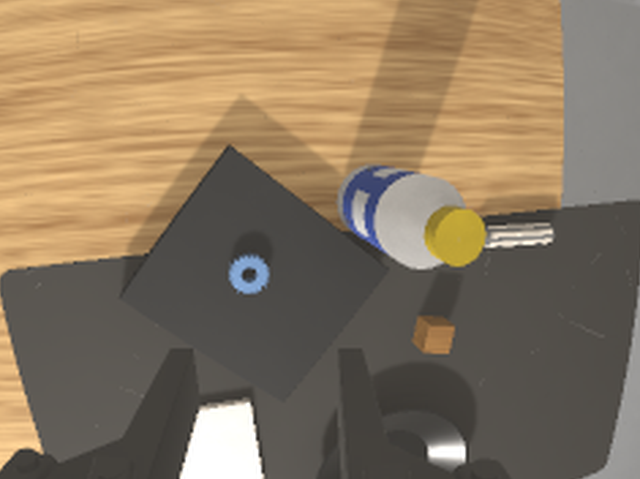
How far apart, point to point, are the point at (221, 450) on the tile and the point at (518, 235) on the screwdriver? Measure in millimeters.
299 mm
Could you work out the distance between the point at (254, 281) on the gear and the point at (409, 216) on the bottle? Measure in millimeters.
125 mm
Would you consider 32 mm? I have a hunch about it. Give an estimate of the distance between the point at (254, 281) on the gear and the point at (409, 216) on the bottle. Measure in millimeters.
125 mm
